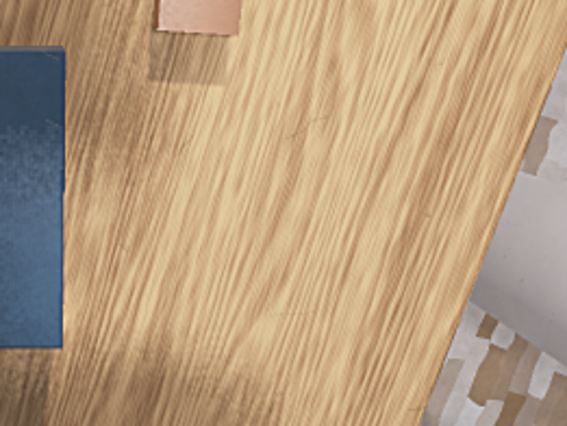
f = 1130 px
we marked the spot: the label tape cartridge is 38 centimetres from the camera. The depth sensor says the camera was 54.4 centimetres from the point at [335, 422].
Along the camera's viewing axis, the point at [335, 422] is 54.4 centimetres out.
